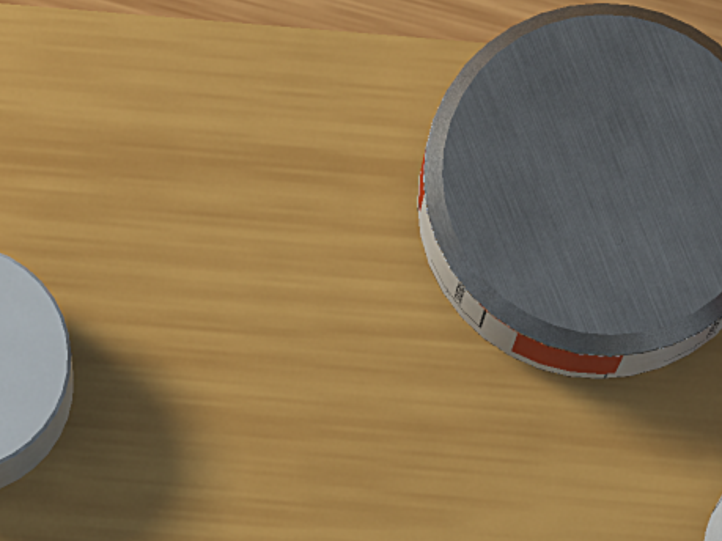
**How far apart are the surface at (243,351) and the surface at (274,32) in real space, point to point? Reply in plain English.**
The direct distance between the surface at (243,351) and the surface at (274,32) works out to 3.1 inches.

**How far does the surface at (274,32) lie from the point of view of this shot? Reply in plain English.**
The depth of the surface at (274,32) is 44 inches.

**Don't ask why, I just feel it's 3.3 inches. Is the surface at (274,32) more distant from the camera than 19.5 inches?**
Yes.

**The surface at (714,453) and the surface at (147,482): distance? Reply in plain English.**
The surface at (714,453) and the surface at (147,482) are 5.3 inches apart.

